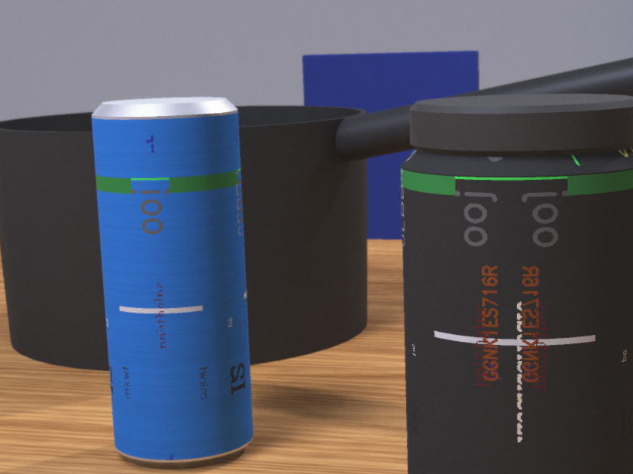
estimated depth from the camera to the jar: 0.387 m
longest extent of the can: 0.134 m
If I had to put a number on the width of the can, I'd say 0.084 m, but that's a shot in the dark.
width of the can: 0.051 m
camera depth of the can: 0.46 m
